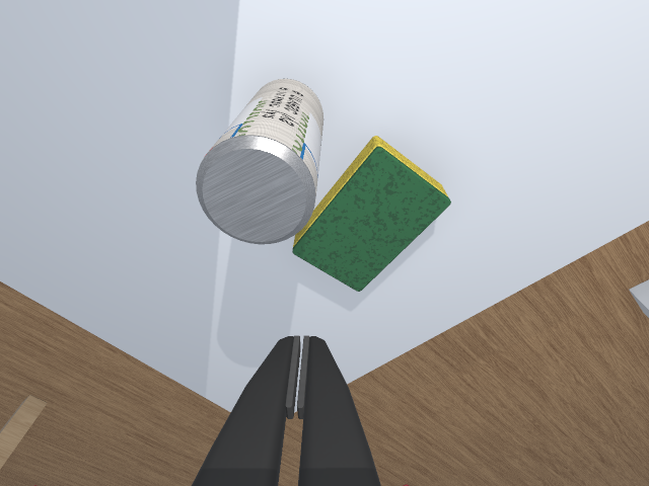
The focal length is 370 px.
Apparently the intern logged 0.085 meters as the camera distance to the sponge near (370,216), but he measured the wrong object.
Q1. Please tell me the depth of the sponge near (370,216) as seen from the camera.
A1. 0.284 meters

